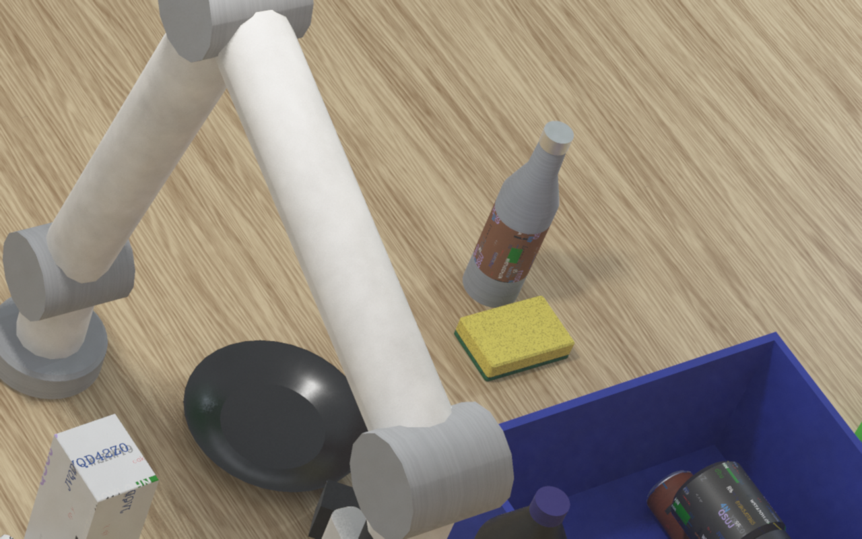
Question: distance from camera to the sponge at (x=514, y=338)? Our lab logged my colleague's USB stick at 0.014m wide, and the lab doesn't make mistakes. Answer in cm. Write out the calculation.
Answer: Actual size: about 7.2 cm
Opposite edges: (504, 305), (523, 370)
Size in pixels = sqrt((523 - 504)^2 + (370 - 305)^2) = 68 px
Focal length: about 2790 px
Depth = focal length * actual size / size in pixels = 2790 * 7.2 / 68 = 295.4 cm
